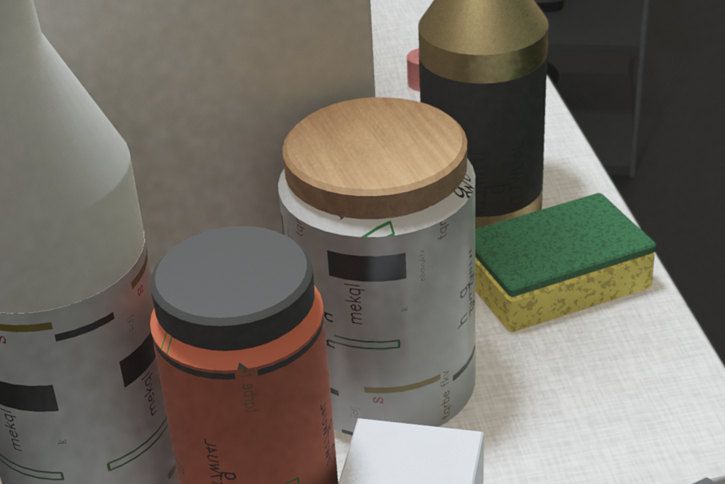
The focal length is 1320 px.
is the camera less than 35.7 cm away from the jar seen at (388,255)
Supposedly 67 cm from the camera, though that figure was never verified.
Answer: Nope
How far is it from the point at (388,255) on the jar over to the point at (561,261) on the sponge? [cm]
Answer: ~15.5 cm
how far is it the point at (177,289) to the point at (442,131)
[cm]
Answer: ~15.7 cm
